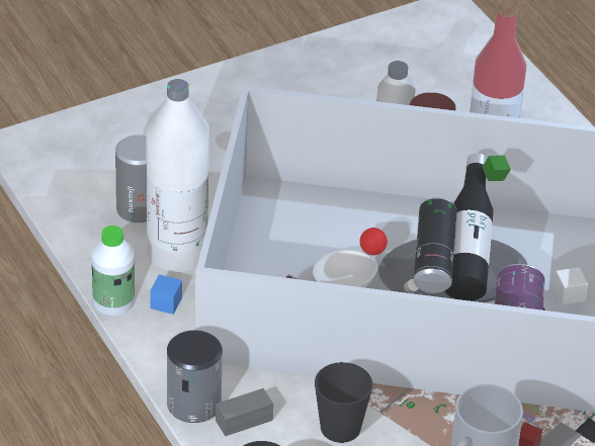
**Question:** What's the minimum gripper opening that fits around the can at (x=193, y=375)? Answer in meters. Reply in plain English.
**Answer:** Looks like 0.07 metres.

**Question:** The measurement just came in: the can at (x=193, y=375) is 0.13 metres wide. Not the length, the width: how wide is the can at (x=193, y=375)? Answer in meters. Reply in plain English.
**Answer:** It's 0.13 metres, as stated.

